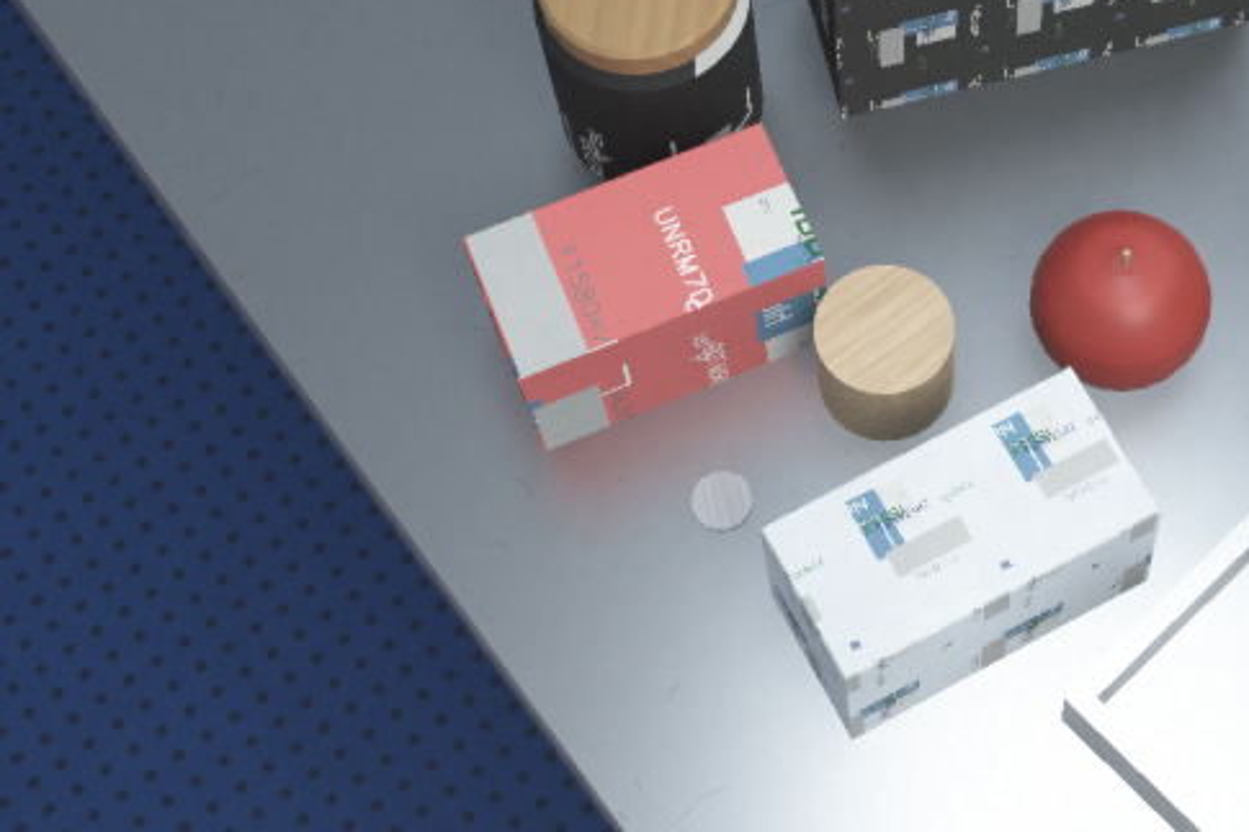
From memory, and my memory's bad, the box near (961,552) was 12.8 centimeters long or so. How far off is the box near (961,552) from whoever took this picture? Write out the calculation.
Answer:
Physical size ≈ 13.5 cm
Edge pixels: (795, 639), (1128, 459)
Apparent size = √((1128 - 795)² + (639 - 459)²) = 379 px
Focal length ≈ 2710 px
Distance = focal length × physical size / apparent size = 2710 × 13.5 / 379 = 96.5 cm
